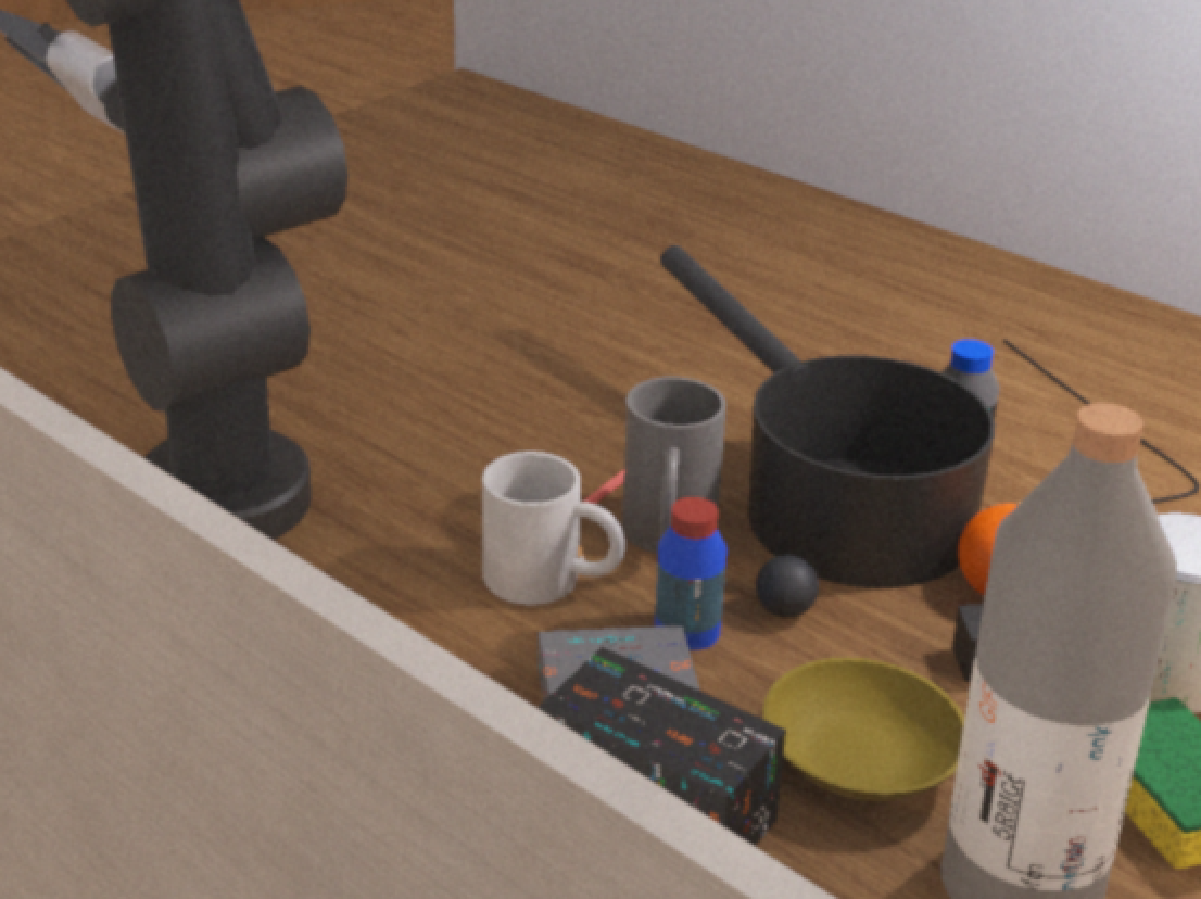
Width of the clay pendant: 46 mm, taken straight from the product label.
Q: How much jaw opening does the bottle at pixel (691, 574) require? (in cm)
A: The bottle at pixel (691, 574) has a width of 4.3 cm.
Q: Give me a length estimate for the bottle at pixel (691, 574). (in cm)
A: The overall length of the bottle at pixel (691, 574) works out to 10.2 cm.
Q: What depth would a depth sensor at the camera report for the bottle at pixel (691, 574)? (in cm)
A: The z-distance from the camera to the bottle at pixel (691, 574) is 117.9 cm.
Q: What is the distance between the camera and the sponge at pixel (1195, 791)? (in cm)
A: The range from the camera to the sponge at pixel (1195, 791) is 103.3 cm.
